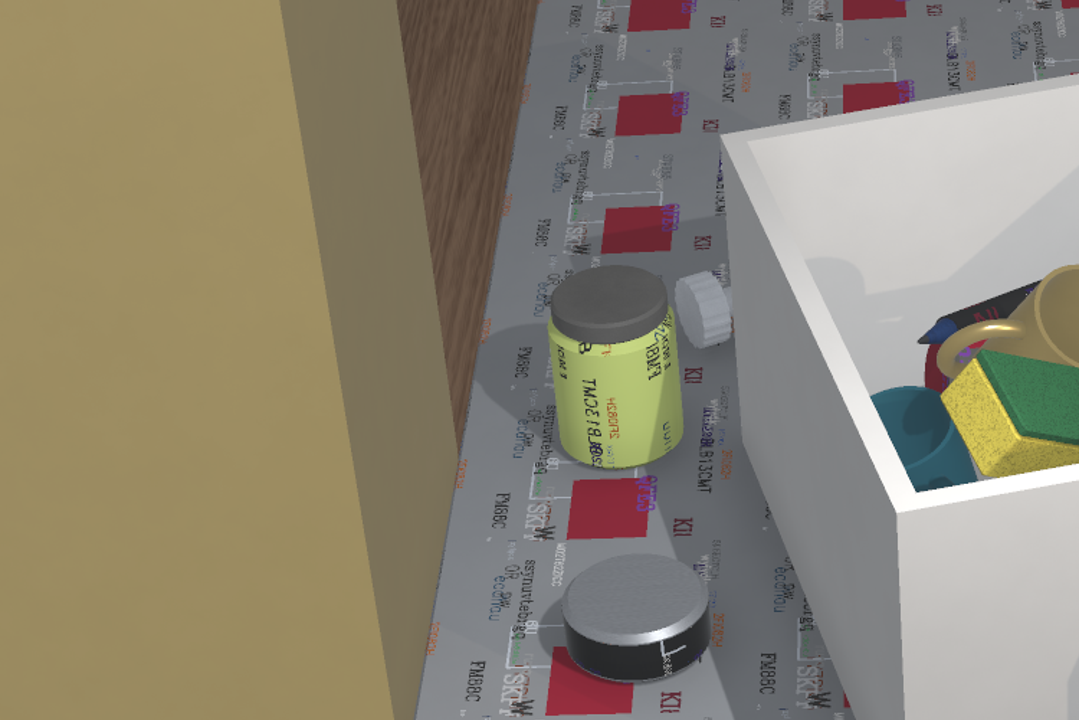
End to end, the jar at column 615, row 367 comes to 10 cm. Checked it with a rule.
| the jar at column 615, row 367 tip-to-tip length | 10 cm. |
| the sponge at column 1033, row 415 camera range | 126 cm. |
